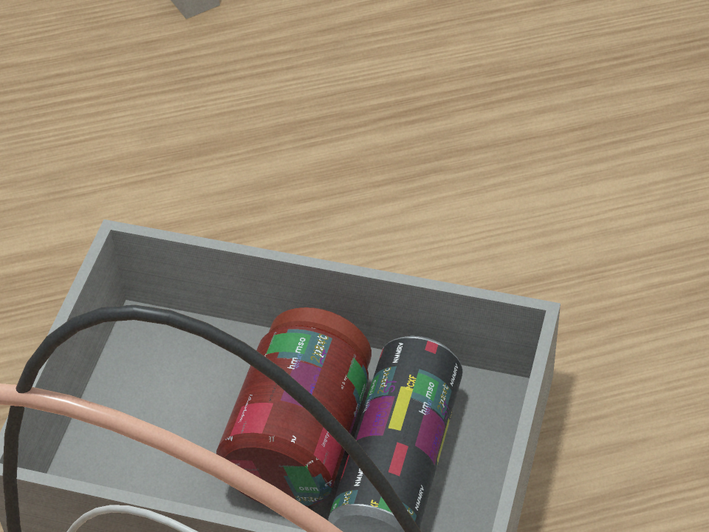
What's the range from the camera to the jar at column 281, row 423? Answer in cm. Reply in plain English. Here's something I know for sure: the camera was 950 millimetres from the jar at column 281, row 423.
Measured from the camera, the jar at column 281, row 423 is 95 cm away.

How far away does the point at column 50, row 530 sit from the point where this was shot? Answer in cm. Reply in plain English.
The distance from the camera to the point at column 50, row 530 is 97.1 cm.

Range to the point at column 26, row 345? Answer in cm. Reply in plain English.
In camera coordinates, the point at column 26, row 345 has a depth of 109.1 cm.

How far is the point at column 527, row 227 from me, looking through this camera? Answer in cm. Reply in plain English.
The distance from the camera to the point at column 527, row 227 is 114.5 cm.

